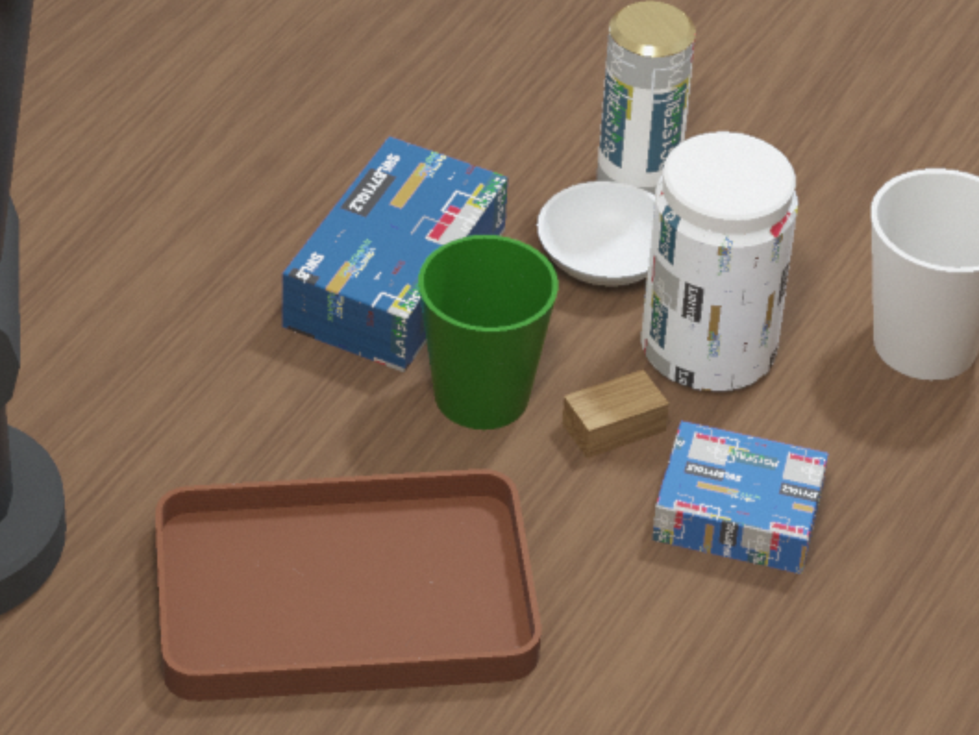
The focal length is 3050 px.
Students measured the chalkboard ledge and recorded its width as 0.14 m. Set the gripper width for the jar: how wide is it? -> approx. 0.08 m
